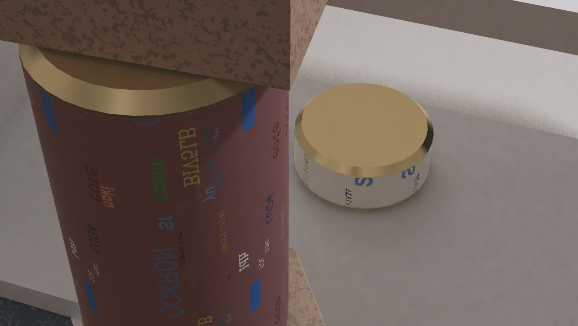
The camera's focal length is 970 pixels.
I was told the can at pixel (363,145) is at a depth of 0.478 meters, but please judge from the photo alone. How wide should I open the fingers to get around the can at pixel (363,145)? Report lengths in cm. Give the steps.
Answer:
Distance ≈ 58.4 cm
Endpoints: (294, 146), (432, 146)
Span in the image = 432 - 294 = 138 px
Physical span = distance * span in the image / focal length = 58.4 * 138 / 970 = 8.3 cm
